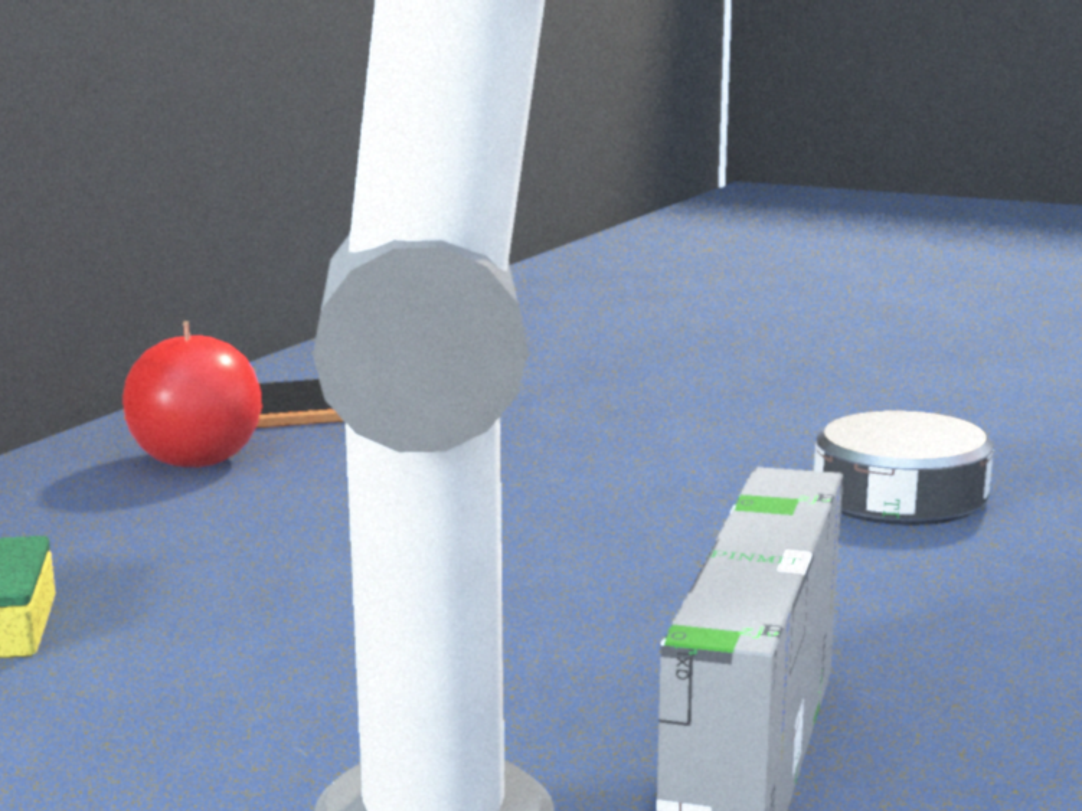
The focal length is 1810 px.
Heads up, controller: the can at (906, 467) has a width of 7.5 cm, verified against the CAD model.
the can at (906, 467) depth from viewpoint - 79.7 cm
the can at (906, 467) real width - 7.5 cm
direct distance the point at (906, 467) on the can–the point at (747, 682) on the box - 32.7 cm
